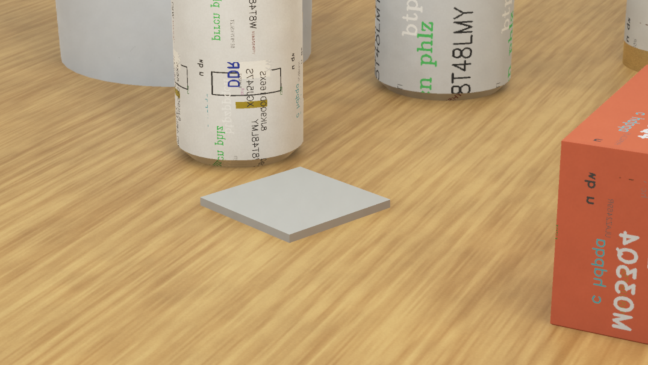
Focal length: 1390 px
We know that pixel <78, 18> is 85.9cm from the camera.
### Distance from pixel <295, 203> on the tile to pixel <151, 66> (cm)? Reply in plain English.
It comes to 22.9cm.

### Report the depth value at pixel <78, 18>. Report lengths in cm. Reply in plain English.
The answer is 85.9cm.

